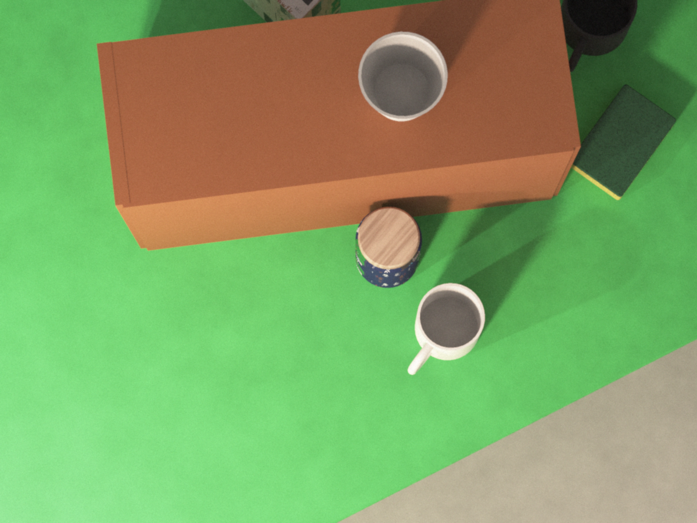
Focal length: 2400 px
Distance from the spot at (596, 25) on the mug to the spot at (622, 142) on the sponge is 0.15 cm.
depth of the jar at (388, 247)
about 2.65 m
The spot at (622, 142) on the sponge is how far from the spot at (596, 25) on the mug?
0.15 cm can't be right. It looks like about 0.15 m.
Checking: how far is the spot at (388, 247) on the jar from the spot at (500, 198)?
about 0.18 m
